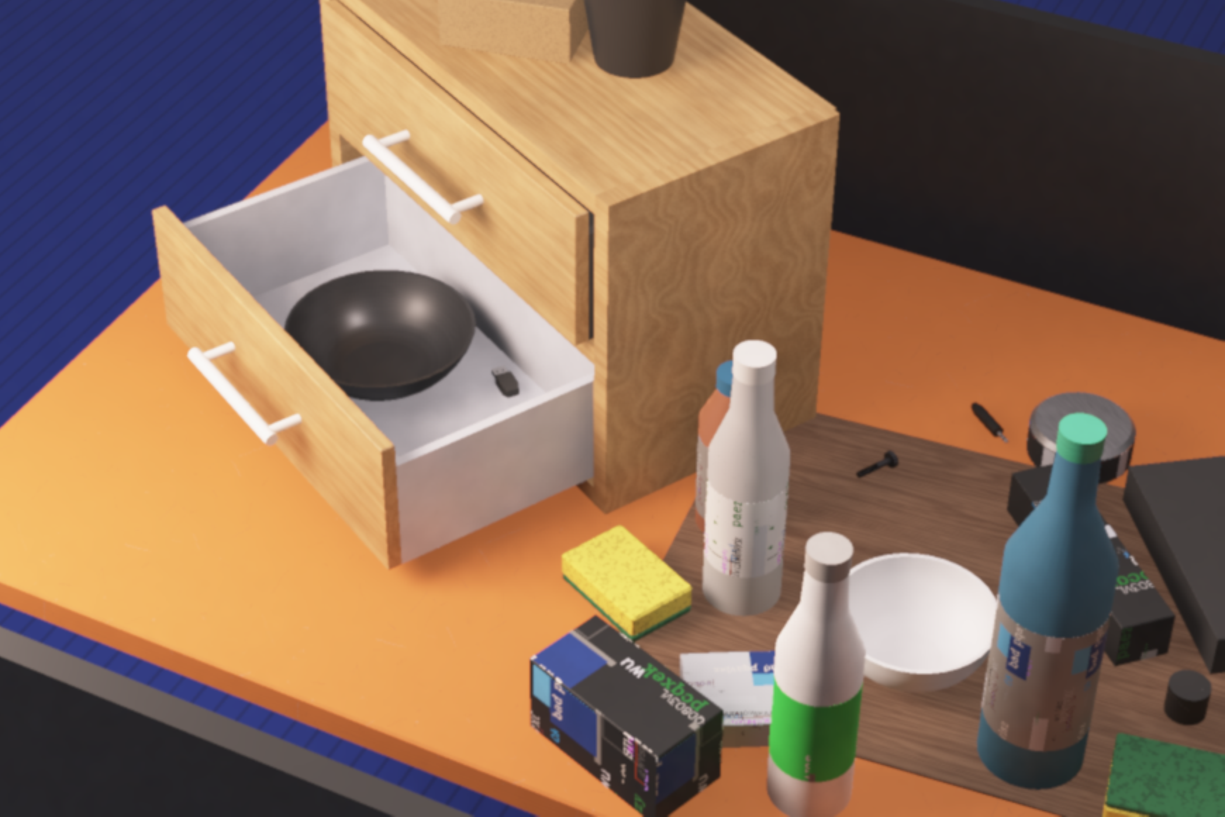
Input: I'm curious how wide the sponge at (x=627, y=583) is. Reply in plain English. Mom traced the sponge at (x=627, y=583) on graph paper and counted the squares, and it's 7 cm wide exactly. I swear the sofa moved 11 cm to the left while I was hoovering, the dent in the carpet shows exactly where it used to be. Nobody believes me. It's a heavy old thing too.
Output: 7 cm, going by the figure you gave.
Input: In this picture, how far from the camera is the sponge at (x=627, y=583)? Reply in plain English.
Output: It's 207 cm away.
